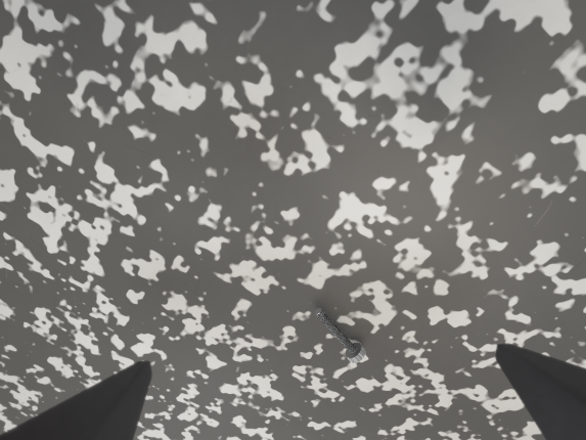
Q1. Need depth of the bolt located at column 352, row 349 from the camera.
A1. 20 centimeters

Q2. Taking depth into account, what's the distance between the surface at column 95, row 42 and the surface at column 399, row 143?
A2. 11 centimeters

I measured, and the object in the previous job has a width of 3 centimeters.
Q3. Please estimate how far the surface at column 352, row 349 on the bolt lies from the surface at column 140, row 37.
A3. 16 centimeters

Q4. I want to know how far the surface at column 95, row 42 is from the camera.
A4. 15 centimeters

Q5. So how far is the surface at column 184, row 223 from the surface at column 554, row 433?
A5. 15 centimeters

